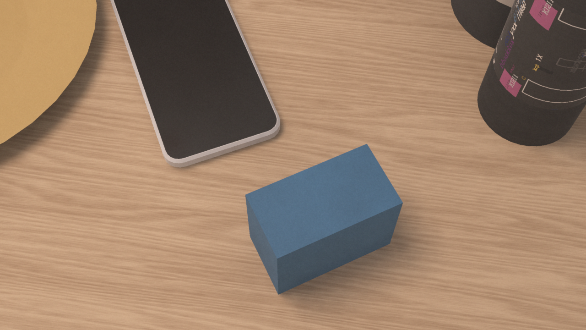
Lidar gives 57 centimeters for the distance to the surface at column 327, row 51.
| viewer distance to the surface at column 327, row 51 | 57 centimeters |
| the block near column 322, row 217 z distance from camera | 43 centimeters |
